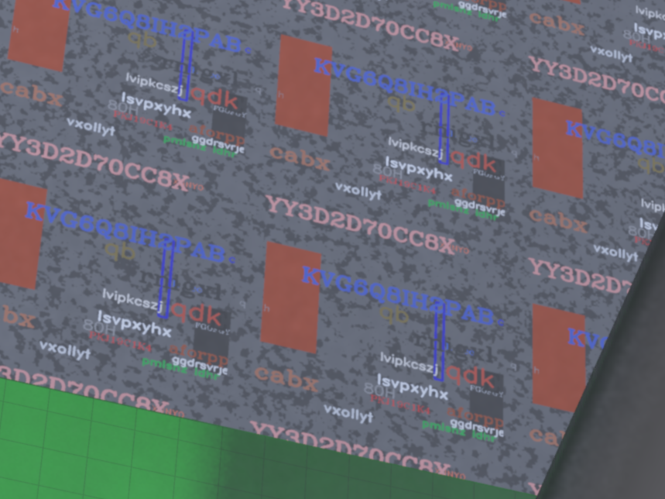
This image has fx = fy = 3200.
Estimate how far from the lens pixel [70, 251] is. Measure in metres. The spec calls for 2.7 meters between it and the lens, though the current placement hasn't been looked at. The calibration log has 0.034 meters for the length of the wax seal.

I'd say 1.93 meters.

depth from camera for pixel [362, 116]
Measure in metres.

Depth: 2.08 meters.

